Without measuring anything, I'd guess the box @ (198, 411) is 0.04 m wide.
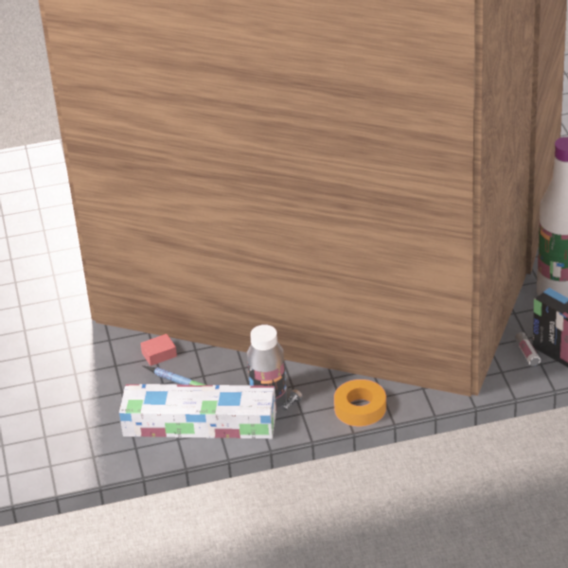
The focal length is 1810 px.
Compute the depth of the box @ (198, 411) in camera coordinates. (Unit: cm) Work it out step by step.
True size ≈ 6.1 cm
Opposite edges: (197, 436), (198, 385)
Size in the image = √((198 - 197)² + (436 - 385)²) = 51 px
Distance from the camera = focal length · true size / size in the image = 1810 · 6.1 / 51 = 216.5 cm
